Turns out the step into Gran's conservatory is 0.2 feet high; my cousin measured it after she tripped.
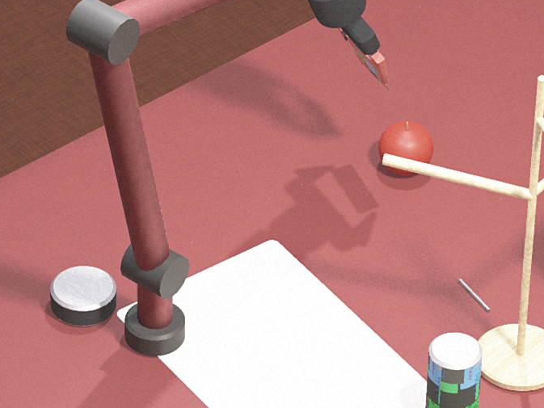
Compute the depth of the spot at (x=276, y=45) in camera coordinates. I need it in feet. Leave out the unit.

18

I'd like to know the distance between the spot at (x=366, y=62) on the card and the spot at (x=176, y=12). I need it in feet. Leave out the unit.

2

